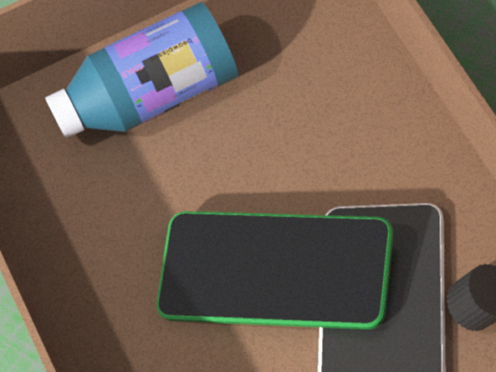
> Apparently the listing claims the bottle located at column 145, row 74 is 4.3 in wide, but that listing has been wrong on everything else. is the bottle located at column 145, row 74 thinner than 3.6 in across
Yep
